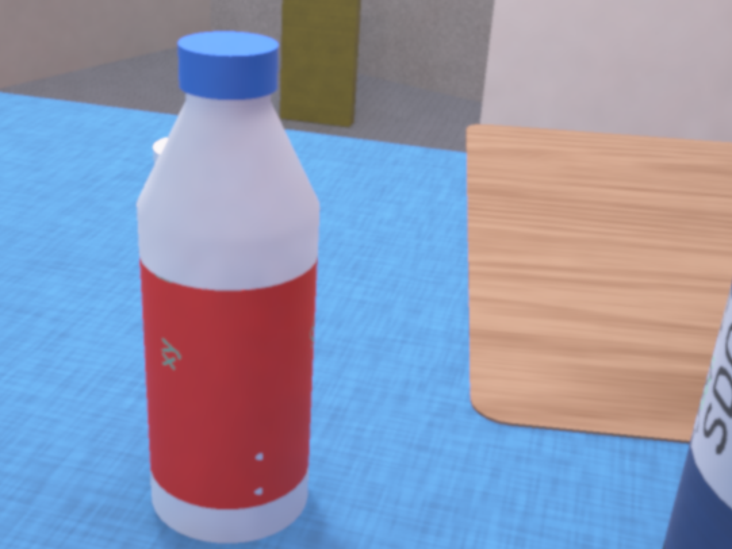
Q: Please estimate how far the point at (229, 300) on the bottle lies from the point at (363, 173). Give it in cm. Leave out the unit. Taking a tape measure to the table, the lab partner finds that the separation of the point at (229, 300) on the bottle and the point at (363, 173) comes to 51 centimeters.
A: 51
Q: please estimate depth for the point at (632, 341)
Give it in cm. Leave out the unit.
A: 64
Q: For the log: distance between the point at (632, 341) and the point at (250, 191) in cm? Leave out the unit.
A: 34
